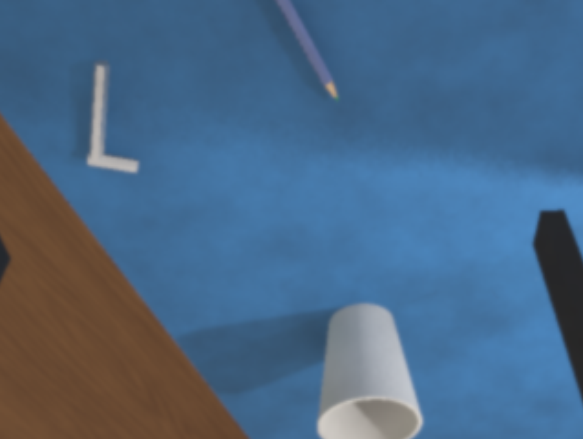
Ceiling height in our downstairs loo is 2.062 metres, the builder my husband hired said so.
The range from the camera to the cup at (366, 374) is 0.551 metres.
